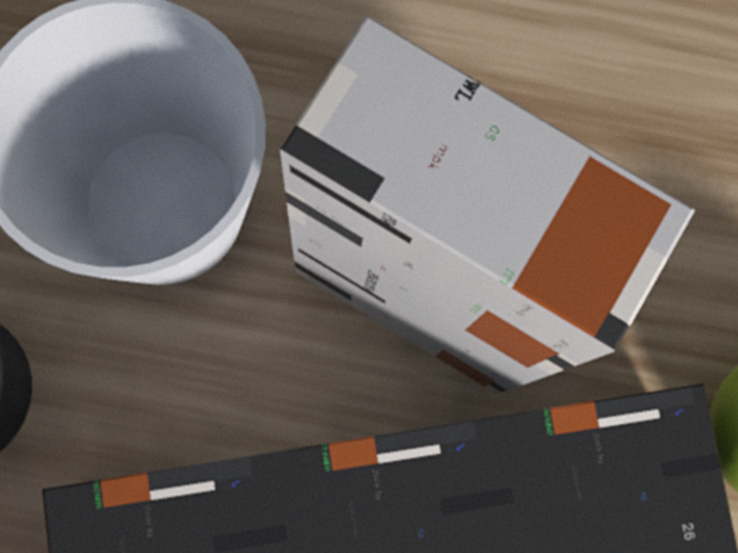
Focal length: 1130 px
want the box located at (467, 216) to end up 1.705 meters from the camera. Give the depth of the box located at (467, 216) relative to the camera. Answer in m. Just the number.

0.26

